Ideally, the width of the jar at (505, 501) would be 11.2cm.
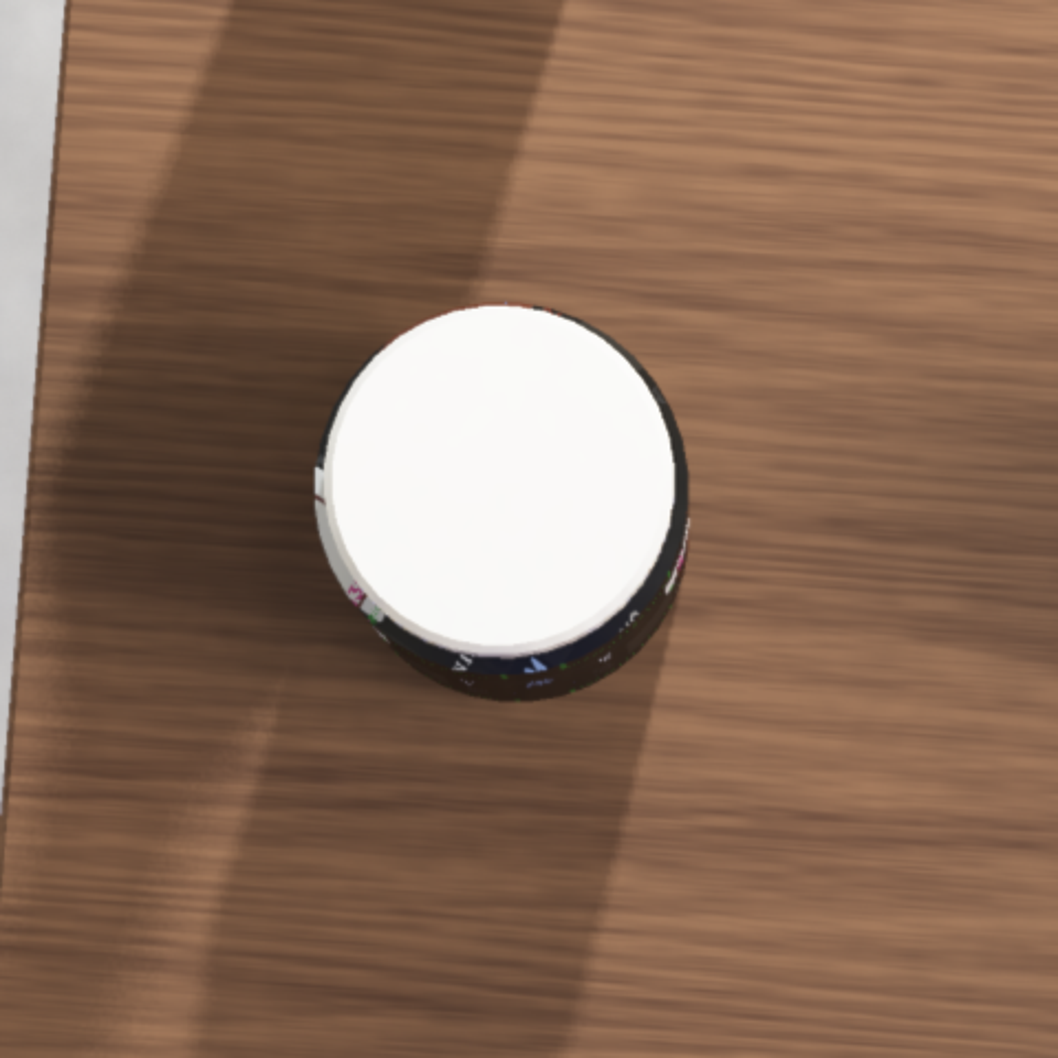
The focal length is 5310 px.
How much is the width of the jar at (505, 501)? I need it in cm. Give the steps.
Depth ~ 120.6 cm
Opposite edges: (316, 501), (688, 501)
Apparent span = 688 - 316 = 372 px
Real span = depth * apparent span / focal length = 120.6 * 372 / 5310 = 8.4 cm
